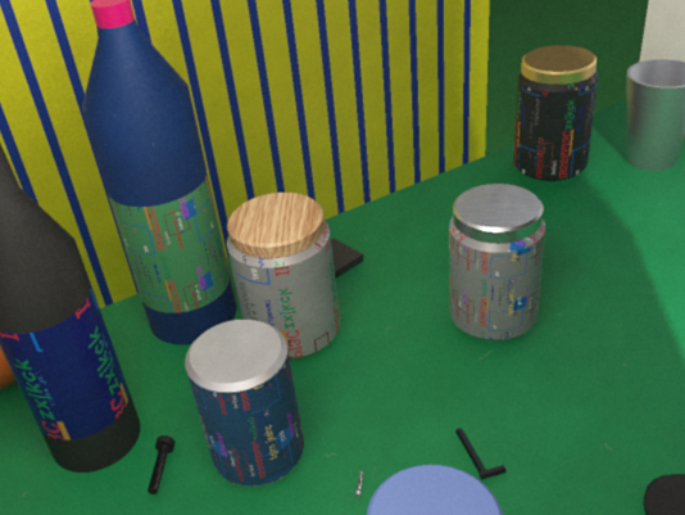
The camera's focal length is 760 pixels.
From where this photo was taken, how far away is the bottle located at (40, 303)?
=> roughly 511 millimetres
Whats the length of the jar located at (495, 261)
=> roughly 134 millimetres
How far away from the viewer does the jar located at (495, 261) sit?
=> roughly 612 millimetres
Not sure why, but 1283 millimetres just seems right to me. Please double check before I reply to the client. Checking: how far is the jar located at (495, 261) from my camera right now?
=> roughly 612 millimetres
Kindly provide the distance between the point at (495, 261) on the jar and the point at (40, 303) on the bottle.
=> roughly 351 millimetres
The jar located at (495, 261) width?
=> roughly 74 millimetres
